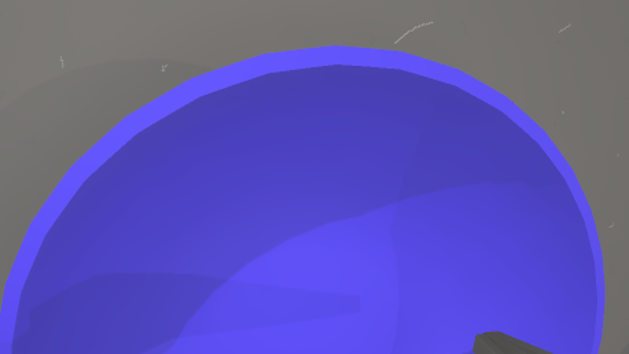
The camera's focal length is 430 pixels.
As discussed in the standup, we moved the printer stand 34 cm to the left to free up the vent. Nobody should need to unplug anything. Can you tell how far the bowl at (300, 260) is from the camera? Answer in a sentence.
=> The depth of the bowl at (300, 260) is 10.3 cm.
